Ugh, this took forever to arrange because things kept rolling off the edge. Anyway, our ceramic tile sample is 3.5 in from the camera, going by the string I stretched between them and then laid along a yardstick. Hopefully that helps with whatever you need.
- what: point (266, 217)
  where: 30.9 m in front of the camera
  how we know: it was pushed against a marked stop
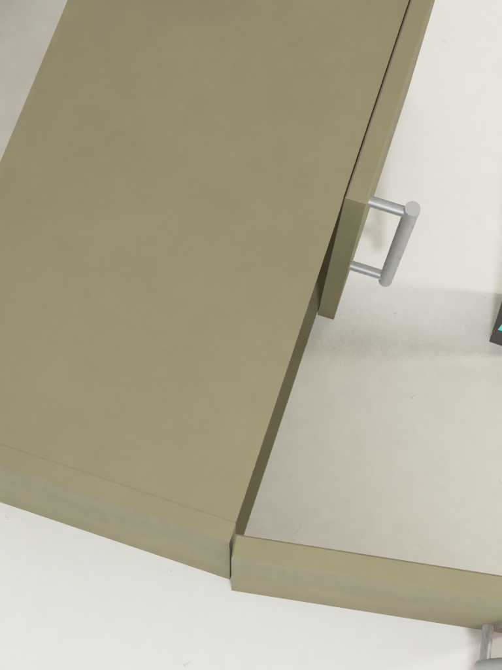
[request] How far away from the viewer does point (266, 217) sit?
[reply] It looks closer to 30.9 in, so I'd double-check that 30.9 m.
